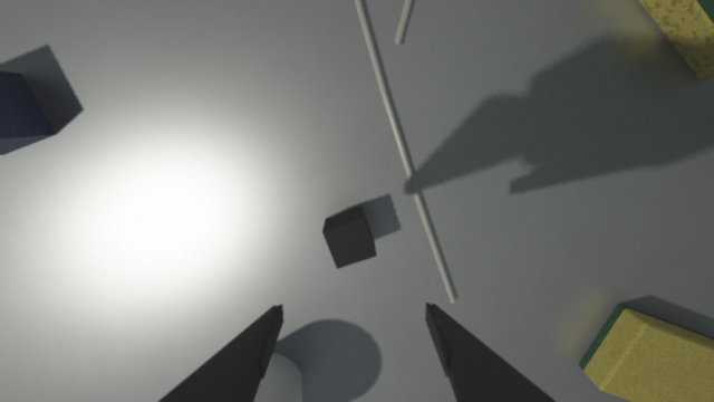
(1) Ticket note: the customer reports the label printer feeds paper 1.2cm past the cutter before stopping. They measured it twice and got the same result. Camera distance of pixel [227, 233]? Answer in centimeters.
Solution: 25.9
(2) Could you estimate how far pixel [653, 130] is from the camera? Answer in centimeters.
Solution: 24.3
